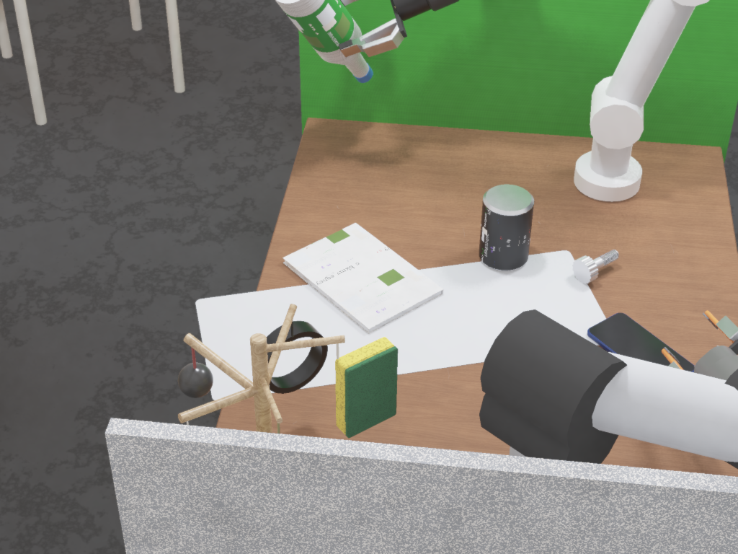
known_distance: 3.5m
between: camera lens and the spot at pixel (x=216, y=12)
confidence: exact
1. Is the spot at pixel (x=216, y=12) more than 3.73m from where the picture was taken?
no
